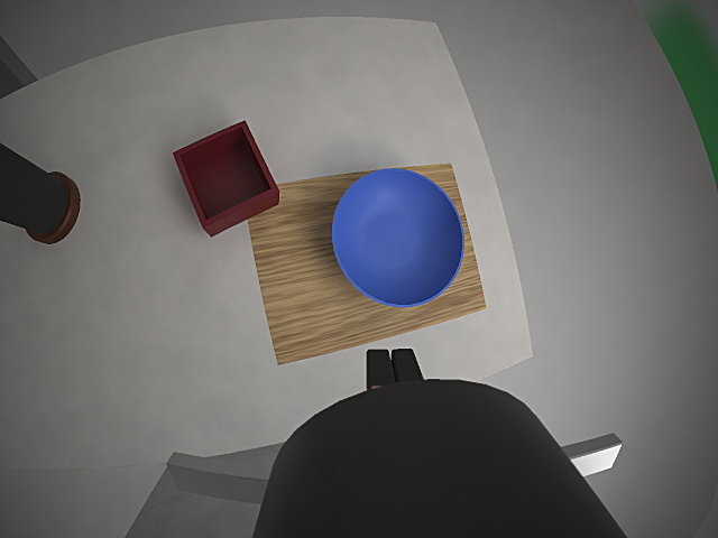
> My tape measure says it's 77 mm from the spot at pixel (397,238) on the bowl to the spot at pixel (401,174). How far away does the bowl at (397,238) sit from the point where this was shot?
approximately 410 mm
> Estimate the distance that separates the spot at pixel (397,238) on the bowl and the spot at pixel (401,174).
77 mm
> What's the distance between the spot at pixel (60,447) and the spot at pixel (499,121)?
approximately 1801 mm
